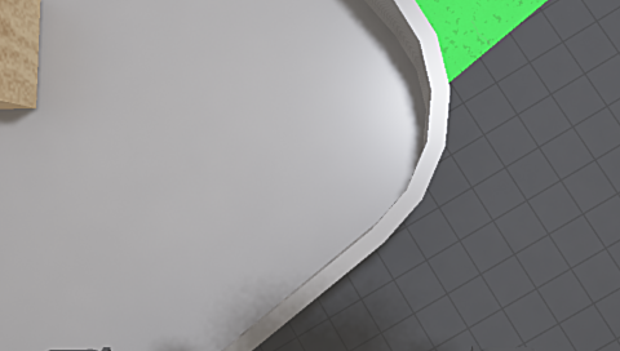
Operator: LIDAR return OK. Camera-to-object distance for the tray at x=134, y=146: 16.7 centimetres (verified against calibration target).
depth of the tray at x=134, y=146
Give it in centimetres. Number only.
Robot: 16.7
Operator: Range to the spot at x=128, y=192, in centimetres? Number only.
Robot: 16.7
